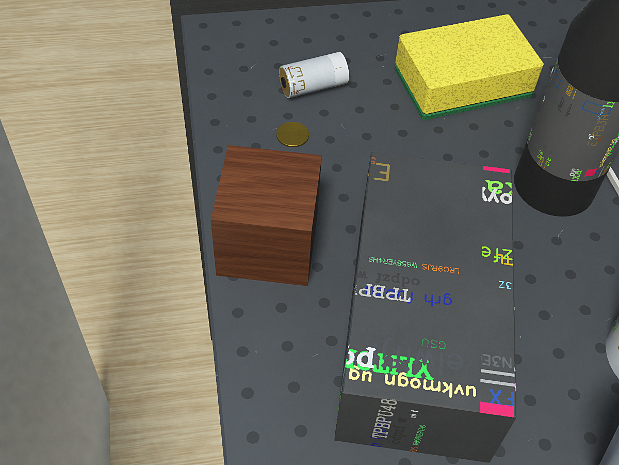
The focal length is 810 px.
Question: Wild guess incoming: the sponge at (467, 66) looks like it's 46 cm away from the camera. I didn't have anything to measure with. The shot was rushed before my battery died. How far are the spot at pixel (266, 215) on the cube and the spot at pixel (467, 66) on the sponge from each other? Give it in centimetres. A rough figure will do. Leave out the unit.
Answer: 23

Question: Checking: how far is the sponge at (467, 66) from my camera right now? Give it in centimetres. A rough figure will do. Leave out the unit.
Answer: 62

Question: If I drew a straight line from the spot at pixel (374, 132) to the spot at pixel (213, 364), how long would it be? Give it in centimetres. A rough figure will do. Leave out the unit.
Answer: 82

